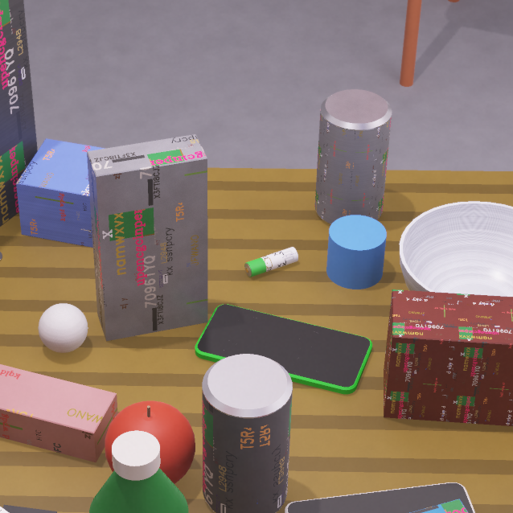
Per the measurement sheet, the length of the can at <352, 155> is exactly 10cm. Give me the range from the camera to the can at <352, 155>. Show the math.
Real span = 10.0 cm (your figure)
Edge pixels: (350, 215), (357, 89)
Span in the image = sqrt((357 - 350)^2 + (215 - 89)^2) = 126 px
Focal length ≈ 1430 px
Depth = focal length * real span / span in the image = 1430 * 10.0 / 126 = 113.5 cm
